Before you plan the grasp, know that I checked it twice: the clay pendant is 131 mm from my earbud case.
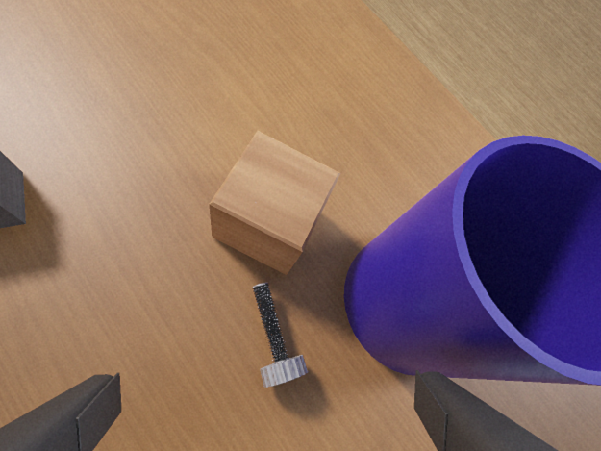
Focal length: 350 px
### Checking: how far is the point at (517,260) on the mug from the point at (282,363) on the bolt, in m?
0.111 metres

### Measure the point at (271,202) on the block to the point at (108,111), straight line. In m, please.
0.114 metres

